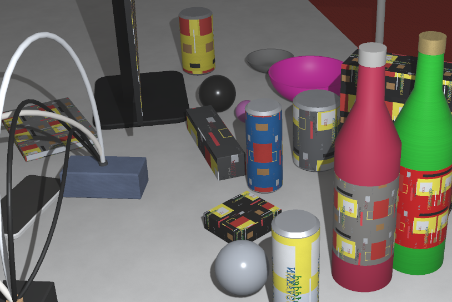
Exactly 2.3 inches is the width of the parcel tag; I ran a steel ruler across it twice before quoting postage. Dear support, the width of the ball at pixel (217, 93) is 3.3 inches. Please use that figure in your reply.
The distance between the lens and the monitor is 75.2 inches.
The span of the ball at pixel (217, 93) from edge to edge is 3.3 inches.
